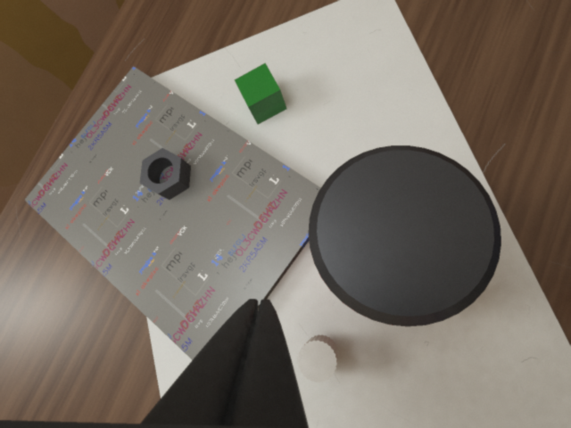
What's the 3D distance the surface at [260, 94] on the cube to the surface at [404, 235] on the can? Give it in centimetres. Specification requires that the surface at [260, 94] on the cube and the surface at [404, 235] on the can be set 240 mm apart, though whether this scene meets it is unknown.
17 centimetres
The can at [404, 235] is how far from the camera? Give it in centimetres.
13 centimetres
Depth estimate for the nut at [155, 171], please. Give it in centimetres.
26.3 centimetres
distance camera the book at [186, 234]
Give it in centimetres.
25.4 centimetres
